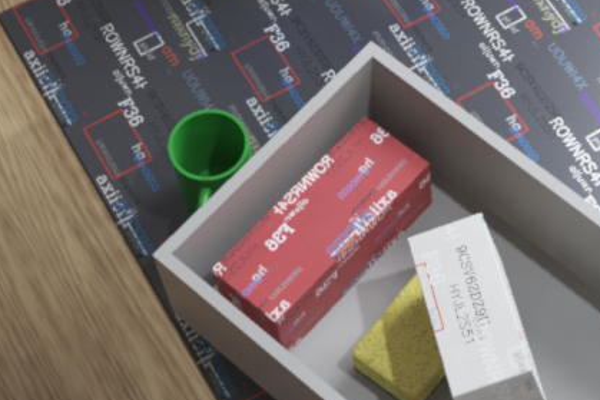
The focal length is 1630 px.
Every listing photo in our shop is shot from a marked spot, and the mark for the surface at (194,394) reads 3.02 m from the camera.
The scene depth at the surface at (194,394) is 3.02 m.
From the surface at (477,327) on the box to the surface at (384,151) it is 0.29 m.
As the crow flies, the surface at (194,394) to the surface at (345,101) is 1.27 m.
